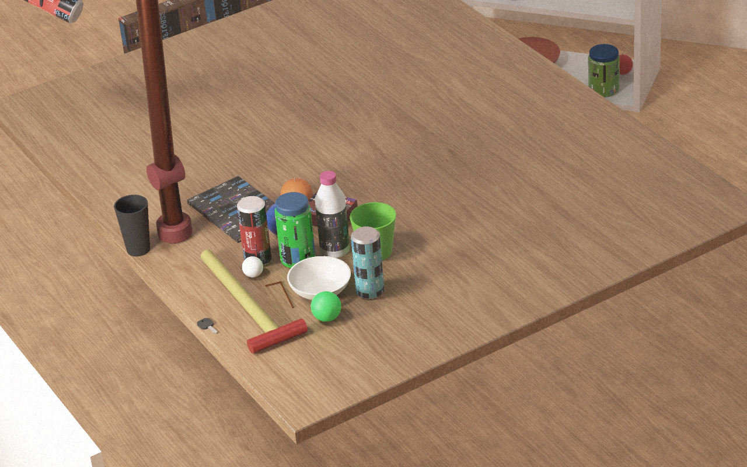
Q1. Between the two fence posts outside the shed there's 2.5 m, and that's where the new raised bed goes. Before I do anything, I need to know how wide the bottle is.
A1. Approx. 0.06 m.

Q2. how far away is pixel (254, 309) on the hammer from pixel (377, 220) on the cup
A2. Approx. 0.32 m.

